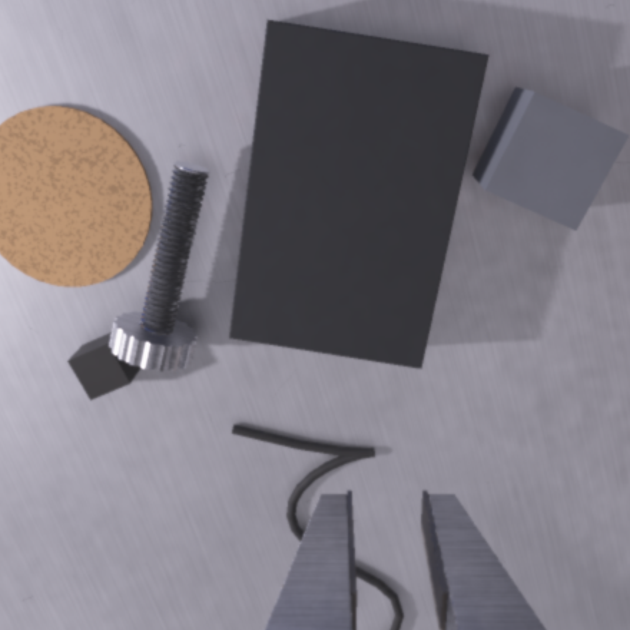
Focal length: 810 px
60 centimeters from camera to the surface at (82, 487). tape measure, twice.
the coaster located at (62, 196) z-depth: 53 centimeters
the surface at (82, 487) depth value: 60 centimeters
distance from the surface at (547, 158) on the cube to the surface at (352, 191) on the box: 11 centimeters
